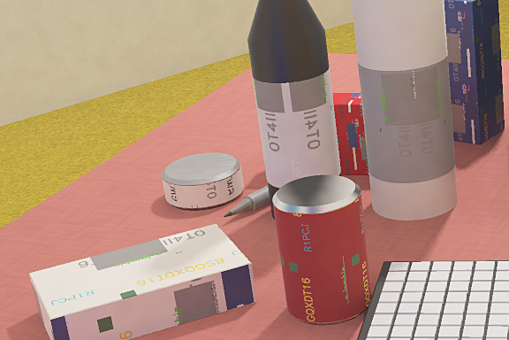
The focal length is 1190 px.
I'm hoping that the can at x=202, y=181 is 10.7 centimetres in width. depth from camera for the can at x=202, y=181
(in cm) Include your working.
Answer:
Real span ~ 8.3 cm
Edges: (163, 188), (241, 175)
Span in the image = sqrt((241 - 163)**2 + (188 - 175)**2) = 79 px
Depth = focal length * real span / span in the image = 1190 * 8.3 / 79 = 125.0 cm
